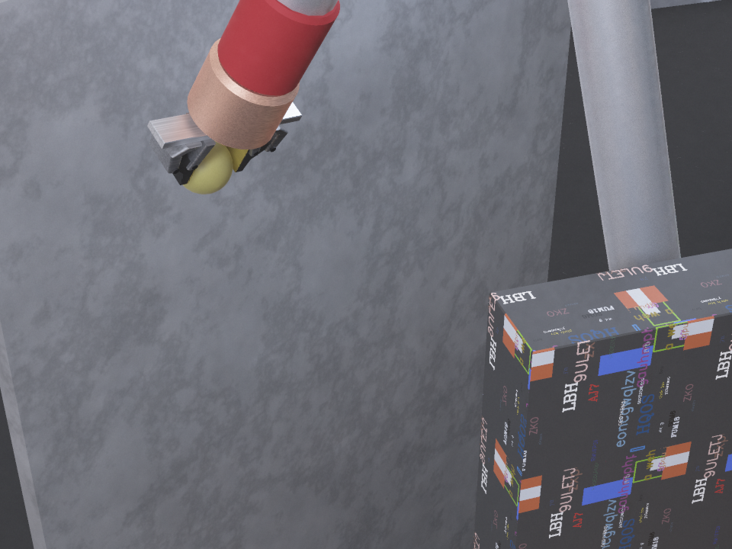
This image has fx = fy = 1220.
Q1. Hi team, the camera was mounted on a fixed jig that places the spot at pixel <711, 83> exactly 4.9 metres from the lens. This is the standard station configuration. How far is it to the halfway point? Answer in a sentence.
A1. That would be 2.45 metres.

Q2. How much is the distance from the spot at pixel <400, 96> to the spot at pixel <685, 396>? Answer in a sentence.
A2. The direct distance between the spot at pixel <400, 96> and the spot at pixel <685, 396> works out to 0.86 metres.

